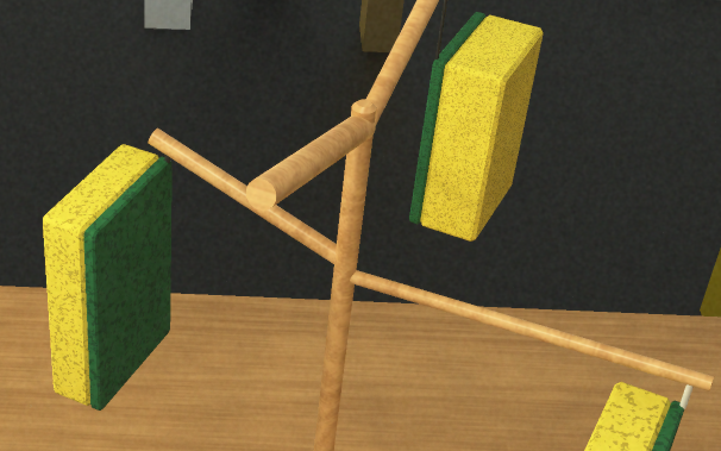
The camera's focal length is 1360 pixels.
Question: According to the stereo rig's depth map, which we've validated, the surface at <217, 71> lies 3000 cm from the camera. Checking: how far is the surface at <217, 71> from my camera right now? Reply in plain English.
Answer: About 2991 mm, going by the photo. Is 3000 cm a typo?

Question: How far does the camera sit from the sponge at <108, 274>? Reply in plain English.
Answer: Approximately 624 mm.

